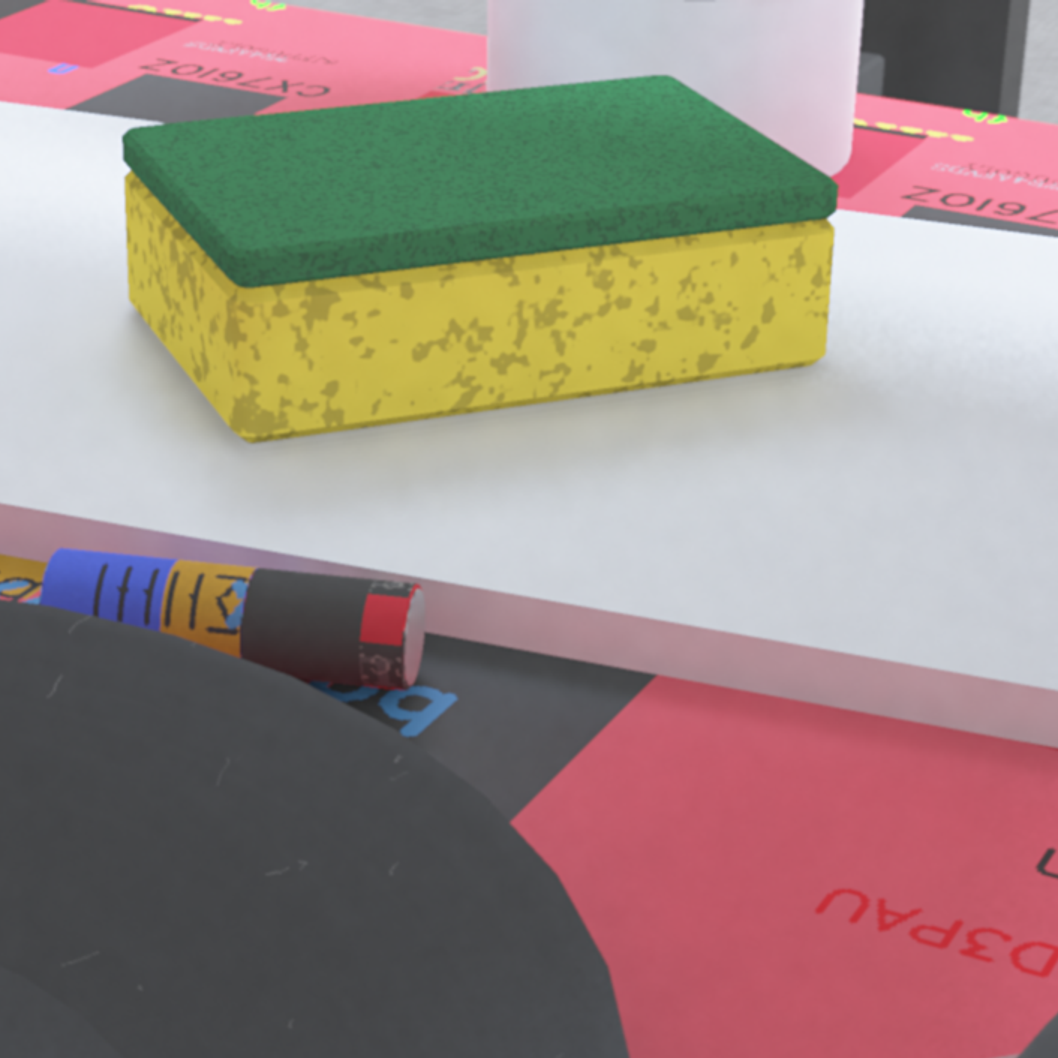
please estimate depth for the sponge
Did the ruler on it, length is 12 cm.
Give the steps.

True size = 12.0 cm (as stated)
Edge pixels: (128, 291), (828, 221)
Size in the image = sqrt((828 - 128)^2 + (291 - 221)^2) = 703 px
Focal length ≈ 2850 px
Distance from the camera = focal length * true size / size in the image = 2850 * 12.0 / 703 = 48.6 cm
